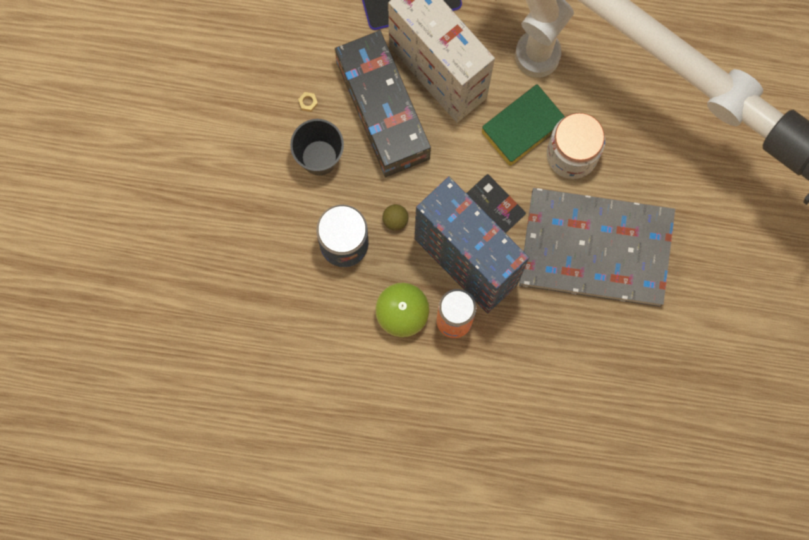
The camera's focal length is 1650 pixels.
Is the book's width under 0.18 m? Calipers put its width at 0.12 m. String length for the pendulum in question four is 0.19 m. Yes
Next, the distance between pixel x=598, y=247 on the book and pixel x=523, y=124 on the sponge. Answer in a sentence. Measured in 3D, the distance from pixel x=598, y=247 on the book to pixel x=523, y=124 on the sponge is 0.17 m.
